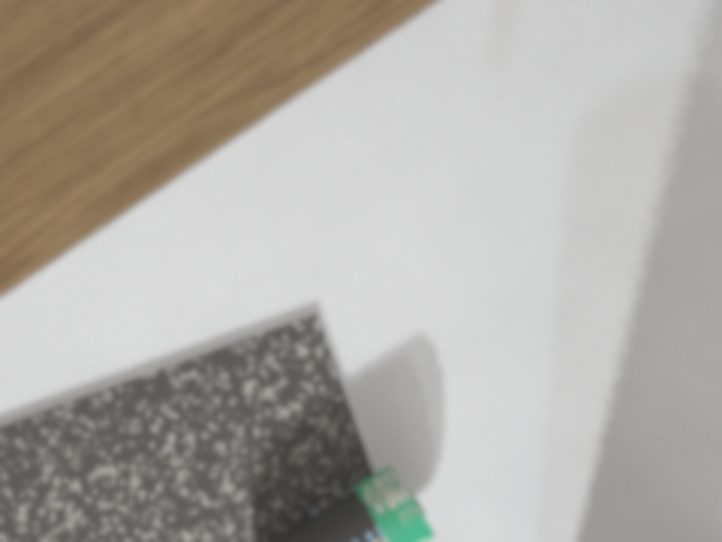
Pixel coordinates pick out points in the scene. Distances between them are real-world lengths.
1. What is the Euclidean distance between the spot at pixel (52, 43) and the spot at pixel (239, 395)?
Roughly 89.4 cm.
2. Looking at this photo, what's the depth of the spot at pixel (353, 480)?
I'd estimate 25.2 cm.
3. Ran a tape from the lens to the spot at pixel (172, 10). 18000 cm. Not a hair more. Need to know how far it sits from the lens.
It looks closer to 103.8 cm, so I'd double-check that 18000 cm.
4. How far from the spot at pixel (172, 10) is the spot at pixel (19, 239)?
They're about 33.2 cm apart.
